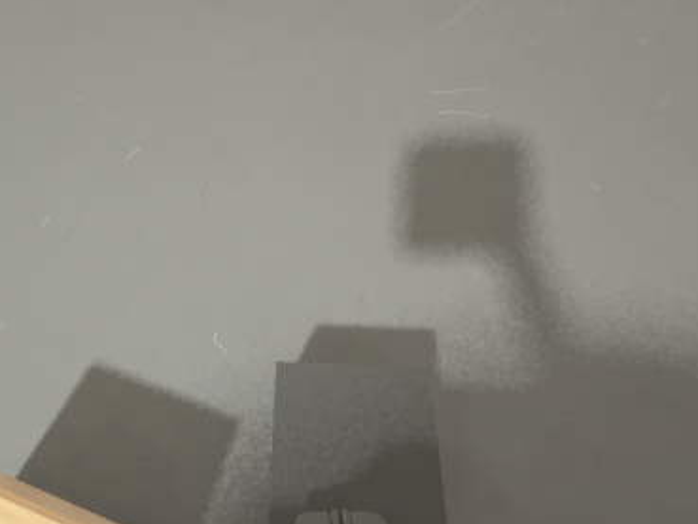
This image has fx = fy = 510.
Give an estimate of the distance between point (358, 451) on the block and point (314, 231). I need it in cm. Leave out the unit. 9.5
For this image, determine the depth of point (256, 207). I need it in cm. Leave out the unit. 19.9
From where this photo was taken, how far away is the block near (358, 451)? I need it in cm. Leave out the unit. 12.3
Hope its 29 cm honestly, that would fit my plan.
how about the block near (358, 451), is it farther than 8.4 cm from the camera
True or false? True.
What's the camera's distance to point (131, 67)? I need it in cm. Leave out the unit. 23.3
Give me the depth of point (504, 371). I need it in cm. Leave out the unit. 17.7
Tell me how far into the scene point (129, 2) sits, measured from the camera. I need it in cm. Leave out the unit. 25.7
